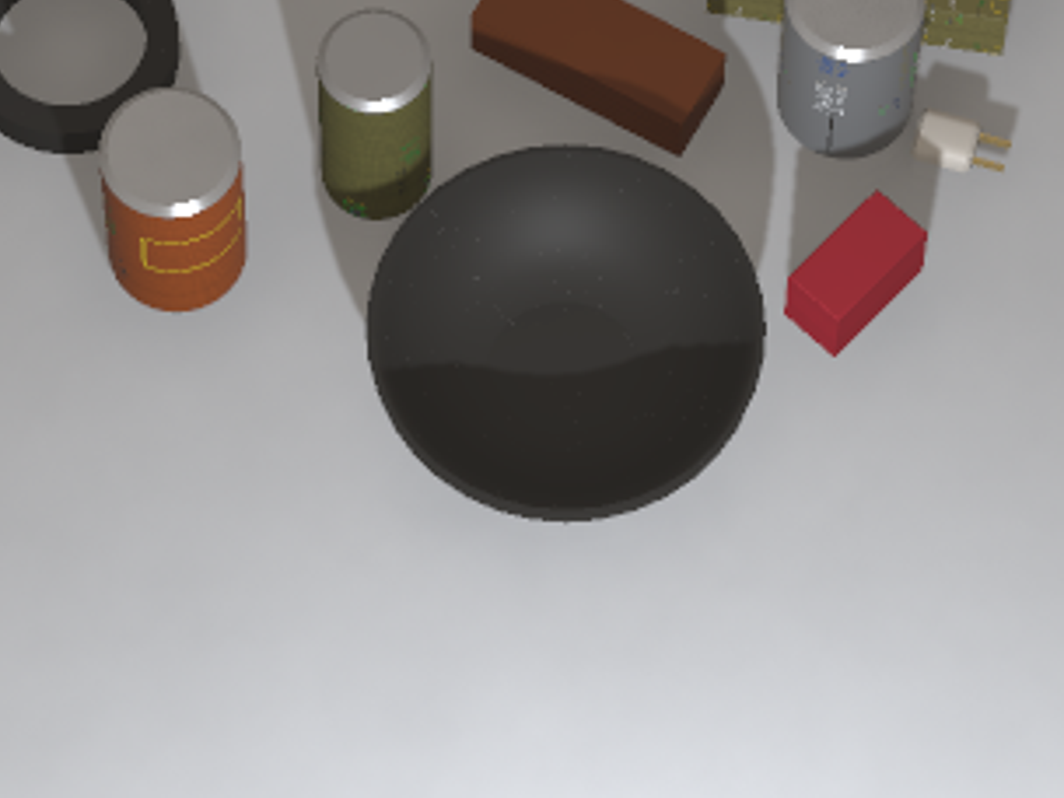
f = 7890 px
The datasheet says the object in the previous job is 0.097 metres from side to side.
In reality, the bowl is 0.19 metres wide.
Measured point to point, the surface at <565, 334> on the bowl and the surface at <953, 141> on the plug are 0.21 metres apart.
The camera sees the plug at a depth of 3.77 metres.
